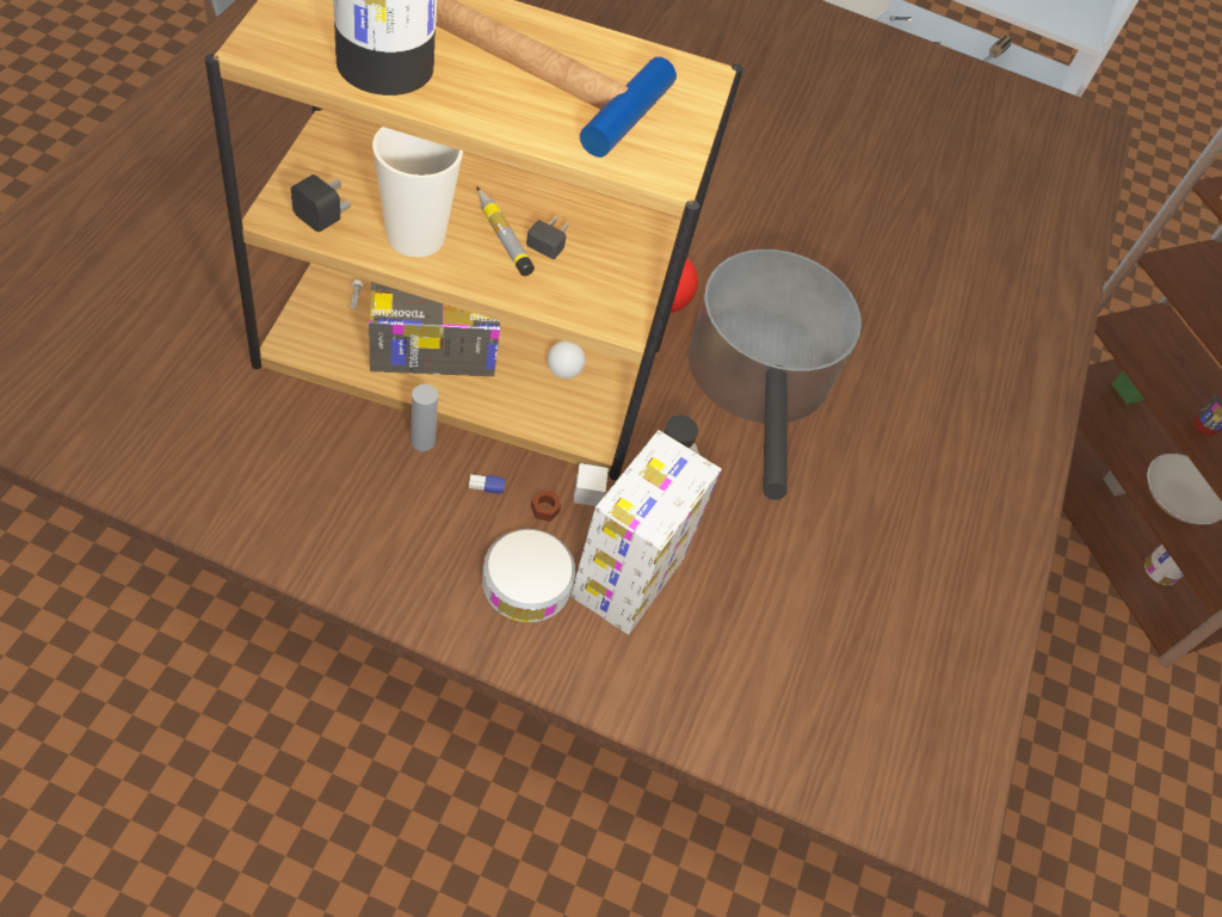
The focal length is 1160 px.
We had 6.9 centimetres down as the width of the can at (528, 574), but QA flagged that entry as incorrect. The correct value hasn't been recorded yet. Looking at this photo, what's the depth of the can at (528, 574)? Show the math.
Real span: about 8.4 cm
Edge pixels: (482, 575), (574, 575)
Span in pixels = 574 - 482 = 92 px
Distance = focal length * real span / span in pixels = 1160 * 8.4 / 92 = 105.9 cm
